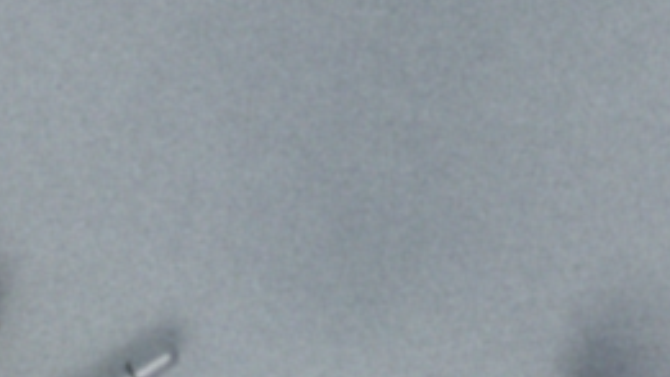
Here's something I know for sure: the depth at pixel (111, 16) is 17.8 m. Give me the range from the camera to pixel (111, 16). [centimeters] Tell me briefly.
17.8 m can't be right. It looks like about 17.8 cm.
